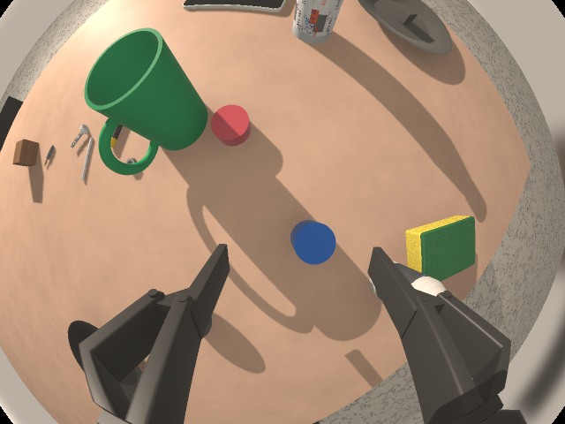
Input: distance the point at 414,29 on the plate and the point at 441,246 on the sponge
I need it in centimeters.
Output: Somewhere around 33.8 cm.
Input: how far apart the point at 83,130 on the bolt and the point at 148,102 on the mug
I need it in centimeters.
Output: approx 19.5 cm
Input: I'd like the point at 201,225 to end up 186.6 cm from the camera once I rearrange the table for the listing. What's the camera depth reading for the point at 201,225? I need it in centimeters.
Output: Estimated at 20.3 cm.
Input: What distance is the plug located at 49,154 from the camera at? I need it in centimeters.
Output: 18.1 cm, roughly.
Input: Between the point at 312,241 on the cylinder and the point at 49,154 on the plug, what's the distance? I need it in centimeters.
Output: Roughly 40.8 cm.
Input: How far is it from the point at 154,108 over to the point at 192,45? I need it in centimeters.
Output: It's about 16.6 cm.
